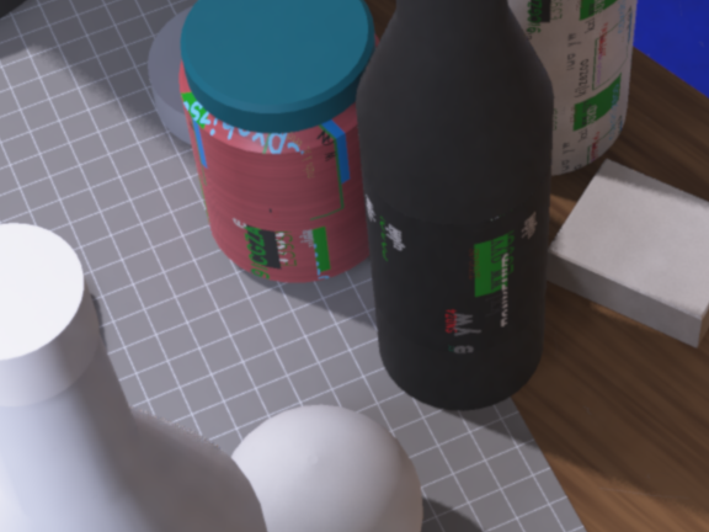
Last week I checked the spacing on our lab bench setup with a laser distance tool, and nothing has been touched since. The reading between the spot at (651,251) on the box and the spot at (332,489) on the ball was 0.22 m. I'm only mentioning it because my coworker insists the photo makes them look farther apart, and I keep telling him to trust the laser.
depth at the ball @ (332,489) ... 0.79 m
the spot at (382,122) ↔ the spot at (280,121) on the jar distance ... 0.1 m
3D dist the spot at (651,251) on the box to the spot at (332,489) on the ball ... 0.22 m
